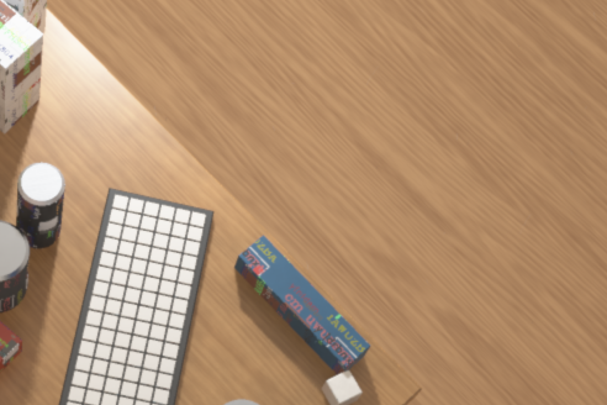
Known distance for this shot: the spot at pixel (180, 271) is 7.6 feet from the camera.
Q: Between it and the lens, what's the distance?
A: 7.6 feet
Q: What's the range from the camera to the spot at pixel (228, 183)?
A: 11.2 feet
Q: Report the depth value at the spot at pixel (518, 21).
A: 12.1 feet
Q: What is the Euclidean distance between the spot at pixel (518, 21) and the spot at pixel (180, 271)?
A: 5.2 feet
